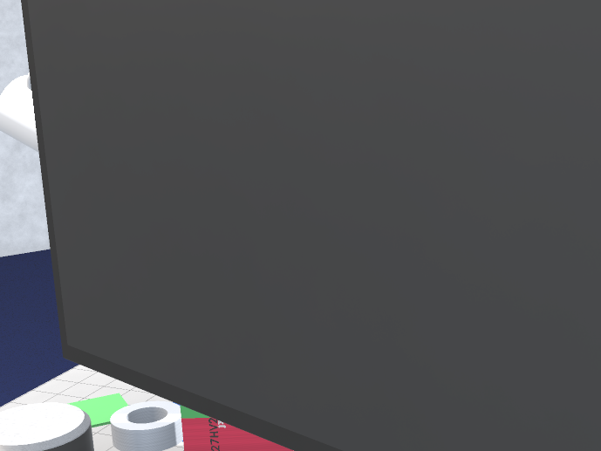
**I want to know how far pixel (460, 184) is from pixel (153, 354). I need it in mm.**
268

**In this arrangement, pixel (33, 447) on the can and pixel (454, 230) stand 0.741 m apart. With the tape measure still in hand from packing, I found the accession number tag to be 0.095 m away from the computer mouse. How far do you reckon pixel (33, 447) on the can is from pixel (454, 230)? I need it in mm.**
741

